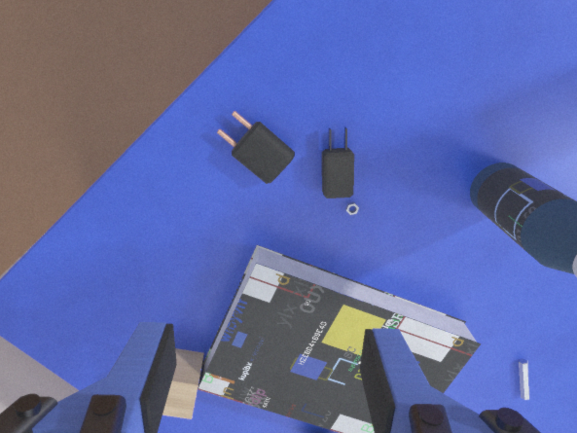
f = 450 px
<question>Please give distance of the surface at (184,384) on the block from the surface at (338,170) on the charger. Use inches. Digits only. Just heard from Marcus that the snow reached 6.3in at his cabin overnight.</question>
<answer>9.6</answer>
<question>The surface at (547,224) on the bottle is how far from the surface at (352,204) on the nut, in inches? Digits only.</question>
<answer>5.8</answer>
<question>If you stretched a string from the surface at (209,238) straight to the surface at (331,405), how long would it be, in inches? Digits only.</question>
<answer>8.2</answer>
